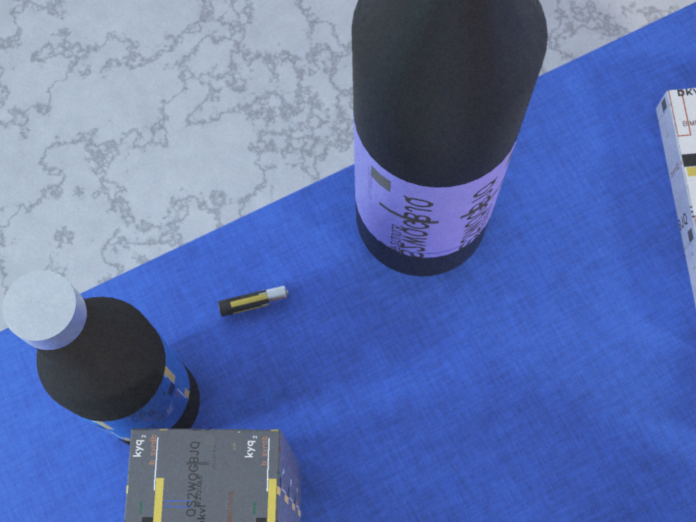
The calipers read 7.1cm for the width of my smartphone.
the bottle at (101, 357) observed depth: 46.5cm.
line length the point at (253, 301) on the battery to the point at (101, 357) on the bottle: 18.8cm.
